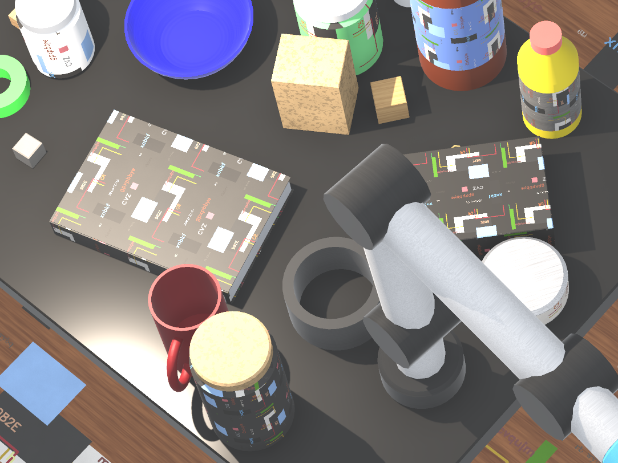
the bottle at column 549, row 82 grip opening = 0.06 m
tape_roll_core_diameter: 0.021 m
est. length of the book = 0.2 m
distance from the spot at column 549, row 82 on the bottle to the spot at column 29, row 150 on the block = 0.53 m
